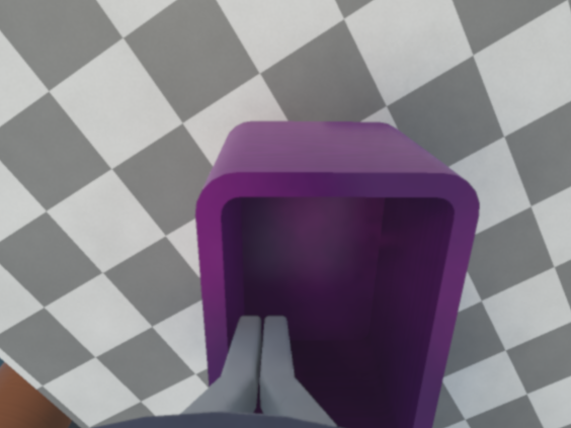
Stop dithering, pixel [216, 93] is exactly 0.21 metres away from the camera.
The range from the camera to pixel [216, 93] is 0.21 metres.
